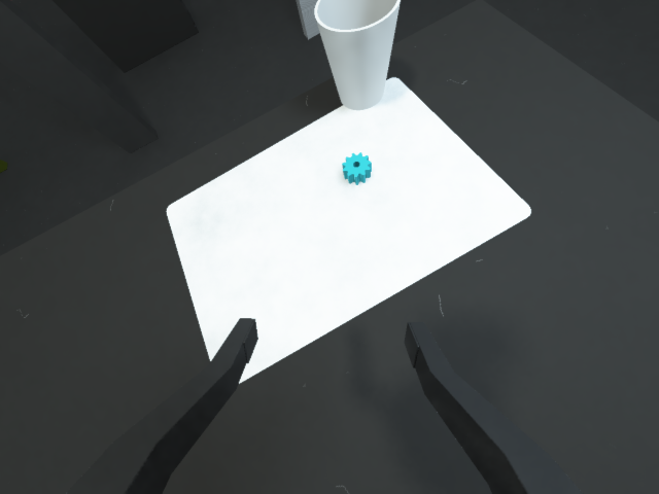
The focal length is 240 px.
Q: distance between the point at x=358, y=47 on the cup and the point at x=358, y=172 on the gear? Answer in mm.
Close to 124 mm.
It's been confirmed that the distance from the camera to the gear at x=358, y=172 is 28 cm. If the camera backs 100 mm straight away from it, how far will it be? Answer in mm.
That would be 380 mm.
